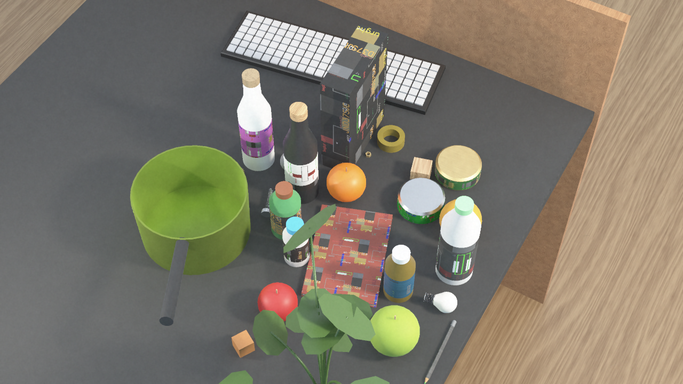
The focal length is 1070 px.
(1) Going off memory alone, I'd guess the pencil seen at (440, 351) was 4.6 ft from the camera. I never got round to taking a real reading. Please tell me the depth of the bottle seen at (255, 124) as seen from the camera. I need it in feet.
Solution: approximately 6.2 ft
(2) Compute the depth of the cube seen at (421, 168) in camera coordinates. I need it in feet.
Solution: approximately 6.4 ft
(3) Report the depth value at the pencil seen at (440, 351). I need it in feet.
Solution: approximately 5.8 ft
